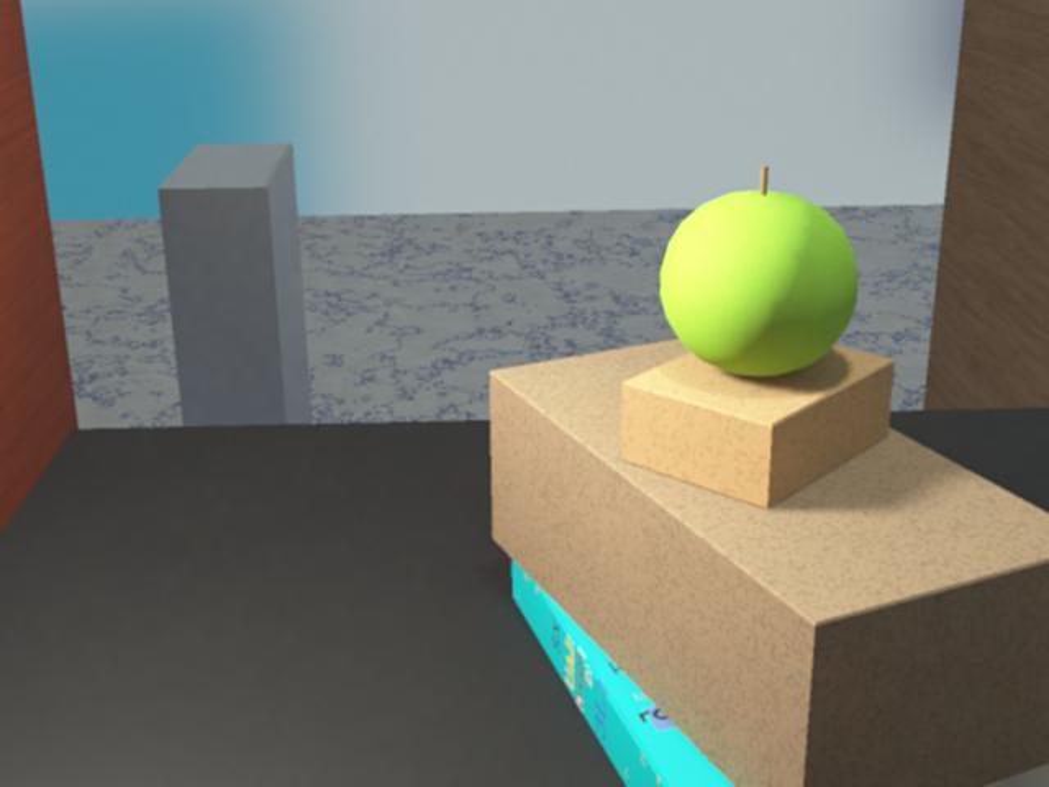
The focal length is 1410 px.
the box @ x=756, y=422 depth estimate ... 0.47 meters.
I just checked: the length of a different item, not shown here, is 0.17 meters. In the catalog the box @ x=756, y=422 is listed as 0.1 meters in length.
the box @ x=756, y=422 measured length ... 0.1 meters.
